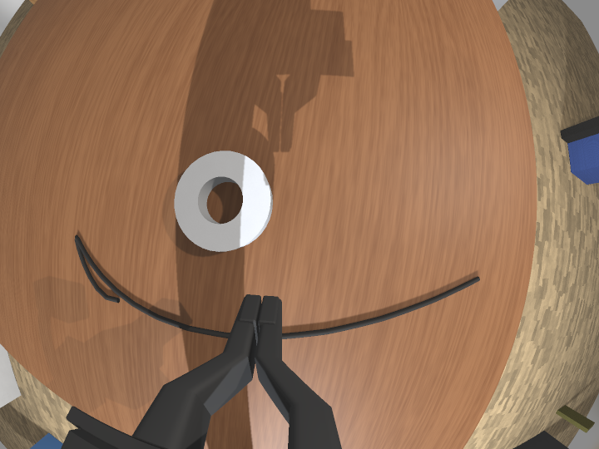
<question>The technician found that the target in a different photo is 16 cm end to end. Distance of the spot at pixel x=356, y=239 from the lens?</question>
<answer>18.1 cm</answer>
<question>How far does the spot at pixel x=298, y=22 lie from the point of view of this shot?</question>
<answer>18.4 cm</answer>
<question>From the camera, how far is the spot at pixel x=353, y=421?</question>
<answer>17.7 cm</answer>
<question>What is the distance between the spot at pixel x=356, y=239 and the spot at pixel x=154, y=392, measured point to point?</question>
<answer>23.5 cm</answer>
